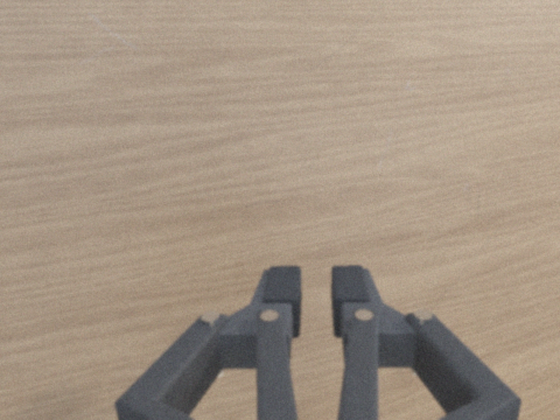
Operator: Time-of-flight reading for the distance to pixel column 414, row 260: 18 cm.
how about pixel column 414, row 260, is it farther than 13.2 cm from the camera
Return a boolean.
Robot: True
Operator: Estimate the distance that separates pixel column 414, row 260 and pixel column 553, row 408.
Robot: 11.7 cm.
